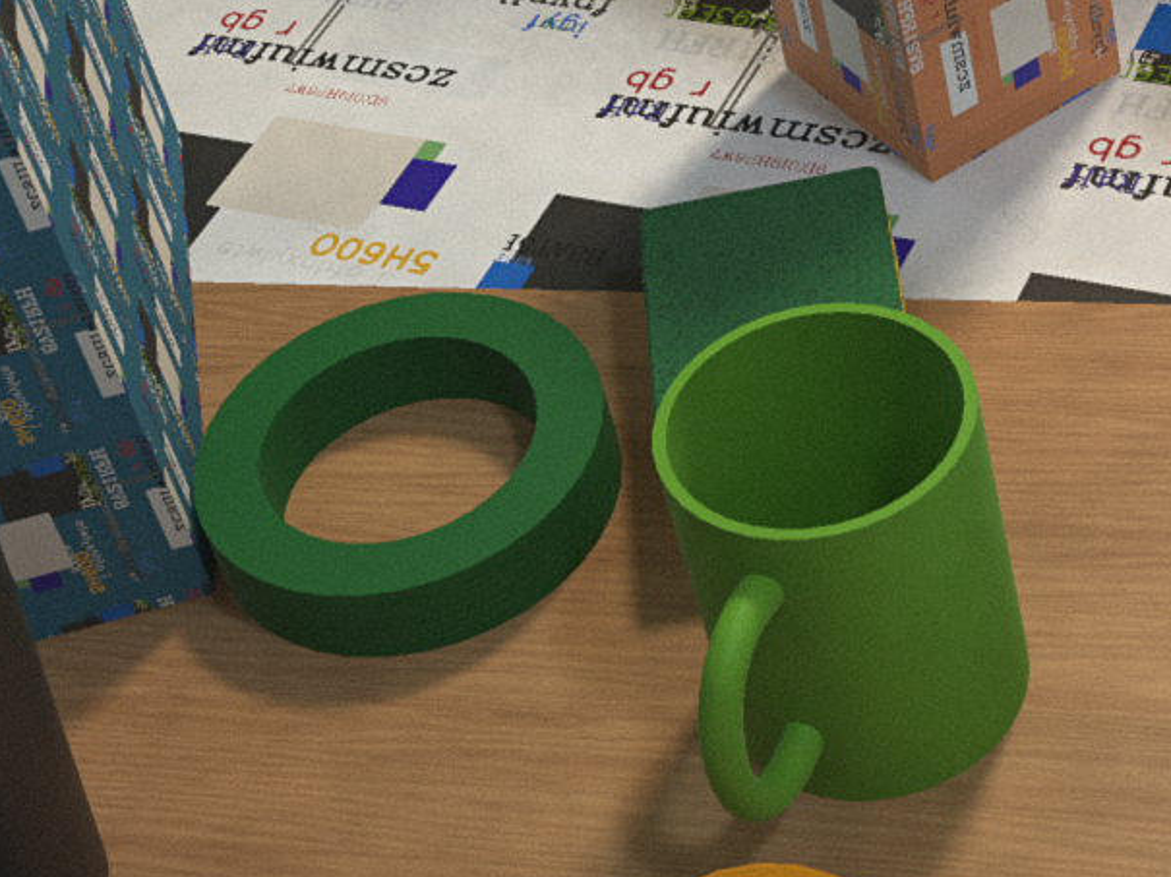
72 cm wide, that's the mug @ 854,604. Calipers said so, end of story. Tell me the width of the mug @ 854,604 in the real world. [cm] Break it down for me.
72 cm can't be right, so I'll go by the picture.
Depth ≈ 71.7 cm
Edges: (691, 580), (1002, 524)
Size in the image = √((1002 − 691)² + (580 − 524)²) = 316 px
Focal length ≈ 3160 px
True size = depth × size in the image / focal length = 71.7 × 316 / 3160 = 7.2 cm
